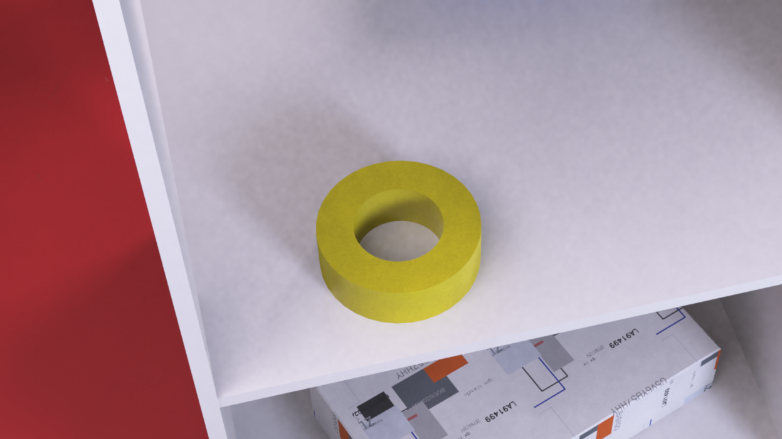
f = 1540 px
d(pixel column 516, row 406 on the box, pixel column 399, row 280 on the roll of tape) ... 0.208 meters
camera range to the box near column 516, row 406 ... 0.721 meters
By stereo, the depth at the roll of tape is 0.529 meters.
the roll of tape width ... 0.057 meters
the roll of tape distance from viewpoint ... 0.529 meters
